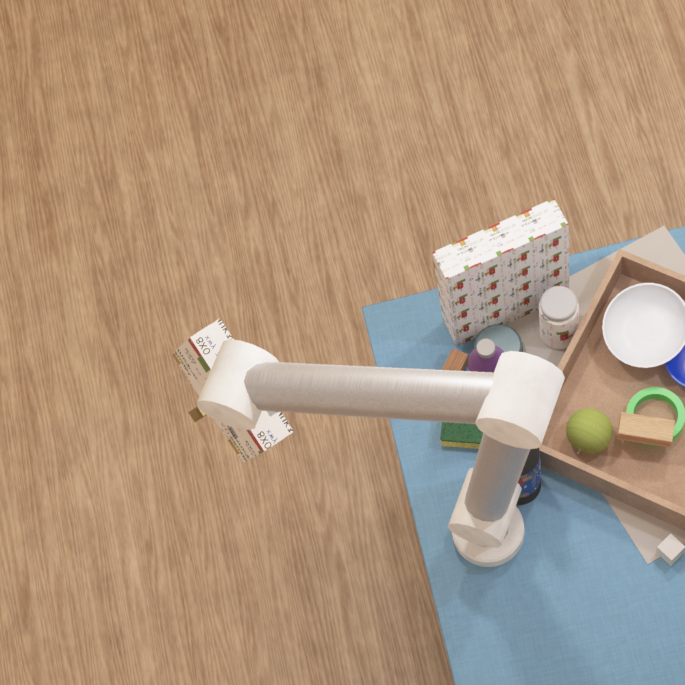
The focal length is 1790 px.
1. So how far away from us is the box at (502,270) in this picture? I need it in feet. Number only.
9.8
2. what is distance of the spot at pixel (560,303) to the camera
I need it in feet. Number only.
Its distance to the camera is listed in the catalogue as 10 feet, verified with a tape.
10
